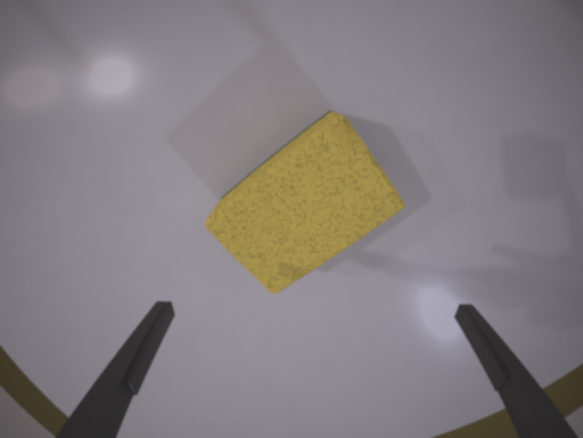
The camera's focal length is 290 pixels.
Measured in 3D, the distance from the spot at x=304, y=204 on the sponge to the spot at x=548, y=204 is 0.207 metres.
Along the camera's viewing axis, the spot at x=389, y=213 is 0.138 metres out.
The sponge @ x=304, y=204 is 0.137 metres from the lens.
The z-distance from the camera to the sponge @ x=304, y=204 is 0.137 metres.
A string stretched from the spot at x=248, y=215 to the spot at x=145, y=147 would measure 0.088 metres.
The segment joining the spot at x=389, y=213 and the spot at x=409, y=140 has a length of 0.055 metres.
